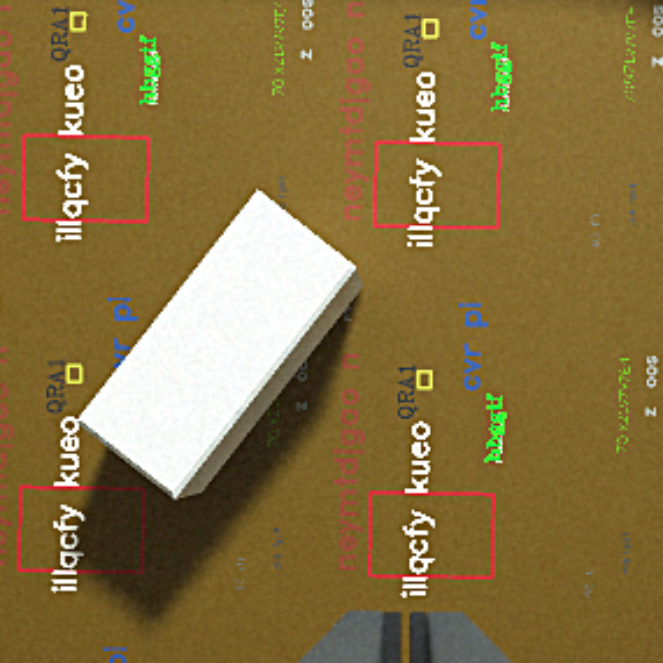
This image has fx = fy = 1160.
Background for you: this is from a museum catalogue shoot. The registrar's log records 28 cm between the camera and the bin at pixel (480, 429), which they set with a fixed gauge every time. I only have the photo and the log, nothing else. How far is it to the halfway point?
It works out to 14 cm.
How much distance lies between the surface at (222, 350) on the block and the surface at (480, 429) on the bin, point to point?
6.9 cm
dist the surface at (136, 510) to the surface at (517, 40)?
It comes to 14.8 cm.
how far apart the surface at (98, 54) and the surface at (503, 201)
I get 10.5 cm.
